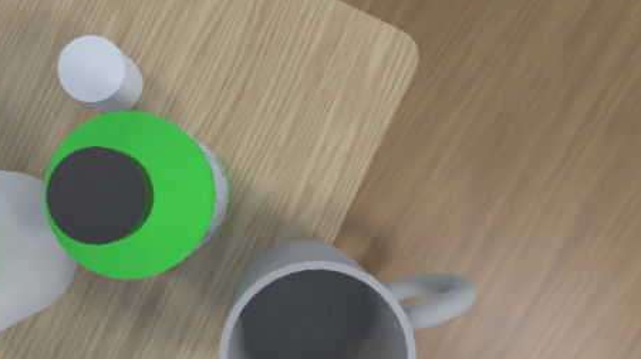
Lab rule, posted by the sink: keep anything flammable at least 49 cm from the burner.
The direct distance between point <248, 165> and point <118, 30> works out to 9.7 cm.
